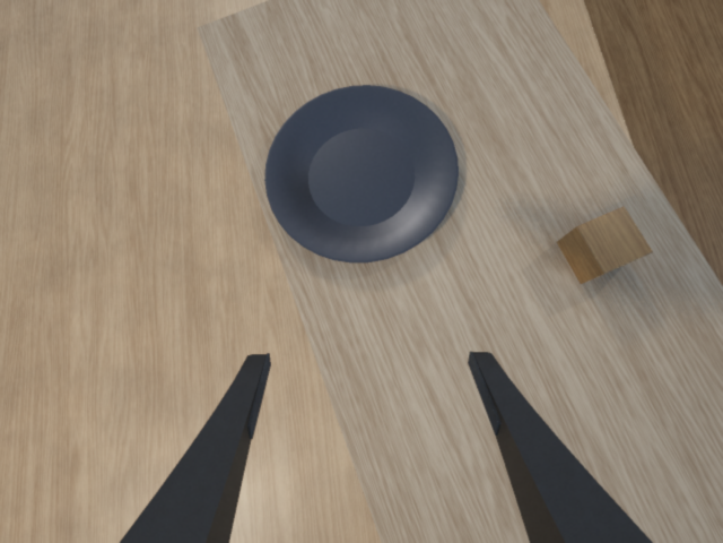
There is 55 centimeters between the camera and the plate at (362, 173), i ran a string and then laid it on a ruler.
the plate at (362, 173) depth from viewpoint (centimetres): 55
